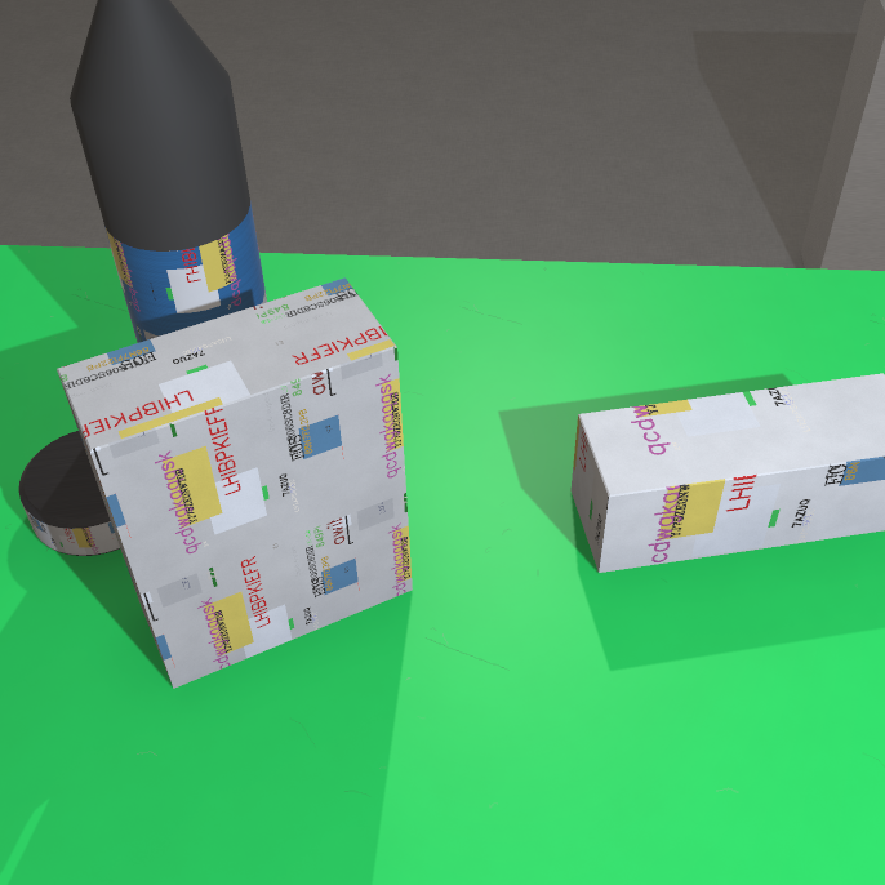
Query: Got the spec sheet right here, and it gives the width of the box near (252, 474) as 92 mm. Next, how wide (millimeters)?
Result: 92 mm
